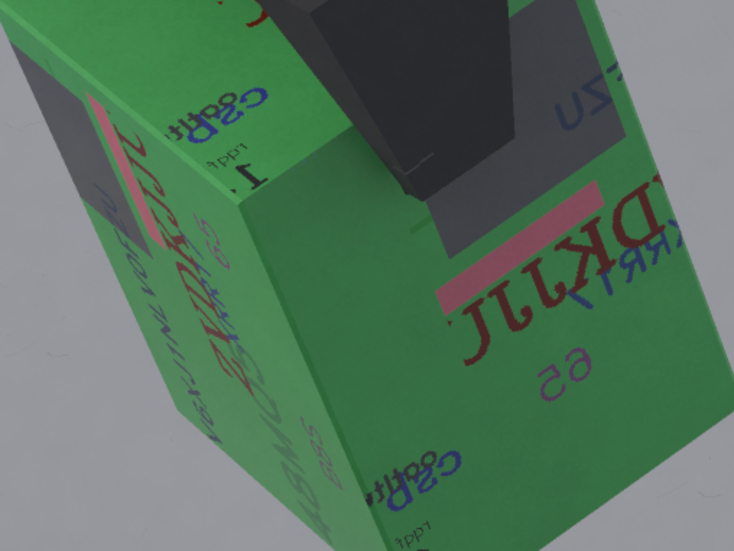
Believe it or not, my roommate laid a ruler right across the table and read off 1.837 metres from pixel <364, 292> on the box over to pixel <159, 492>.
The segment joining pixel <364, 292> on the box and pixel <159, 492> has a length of 1.837 metres.
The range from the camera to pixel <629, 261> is 0.965 metres.
